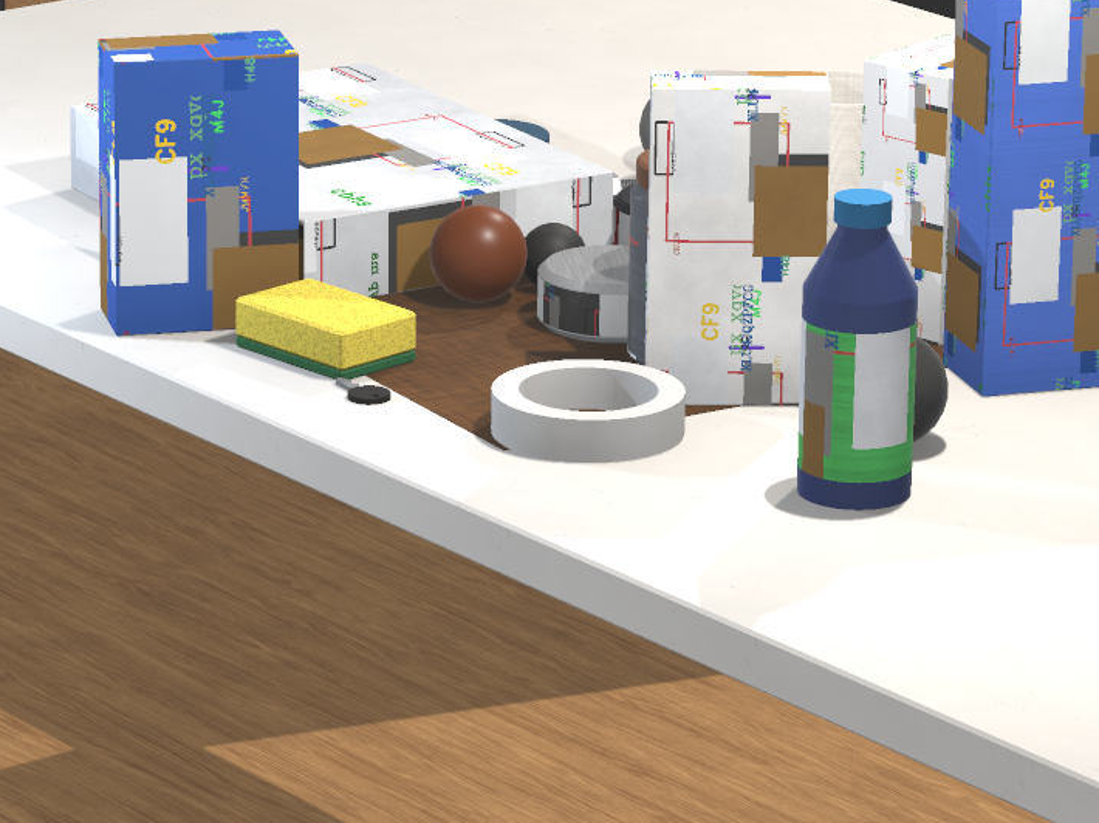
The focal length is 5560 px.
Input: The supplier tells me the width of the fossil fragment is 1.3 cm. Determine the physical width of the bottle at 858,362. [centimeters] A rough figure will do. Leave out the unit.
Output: 6
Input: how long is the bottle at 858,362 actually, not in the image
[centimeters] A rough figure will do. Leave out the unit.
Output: 17
